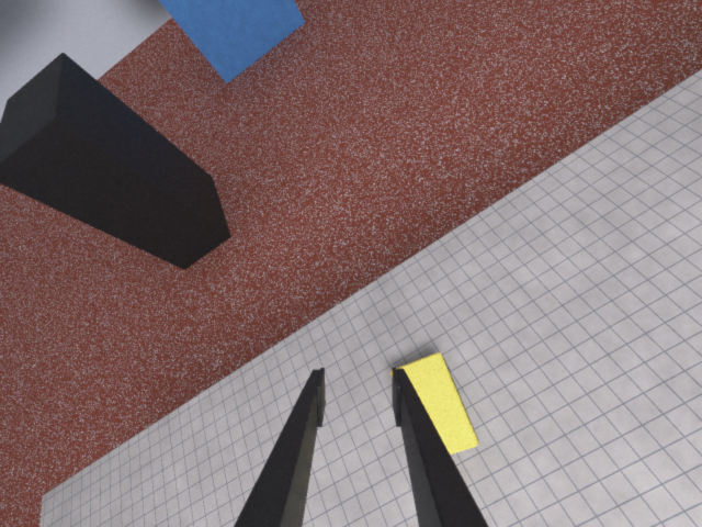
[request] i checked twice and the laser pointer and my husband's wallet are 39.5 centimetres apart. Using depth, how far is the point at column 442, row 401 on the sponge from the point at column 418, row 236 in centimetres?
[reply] 104 centimetres
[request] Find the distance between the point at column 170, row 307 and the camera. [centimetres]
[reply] 173.6 centimetres
